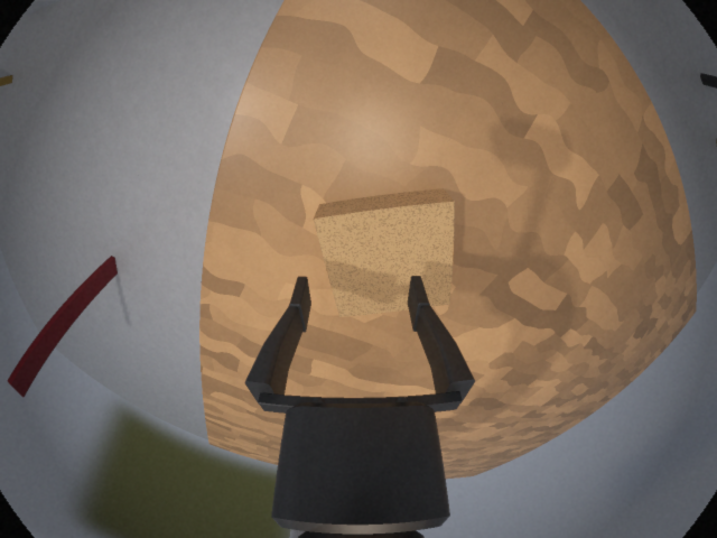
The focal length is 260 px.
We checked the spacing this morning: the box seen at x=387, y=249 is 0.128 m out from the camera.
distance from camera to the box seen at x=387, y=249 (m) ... 0.128
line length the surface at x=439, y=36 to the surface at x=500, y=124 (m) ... 0.055
